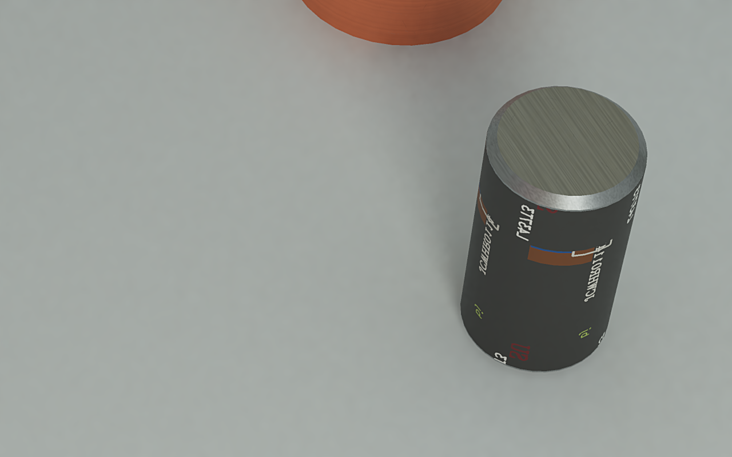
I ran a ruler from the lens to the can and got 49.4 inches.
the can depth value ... 49.4 inches
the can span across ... 3.3 inches
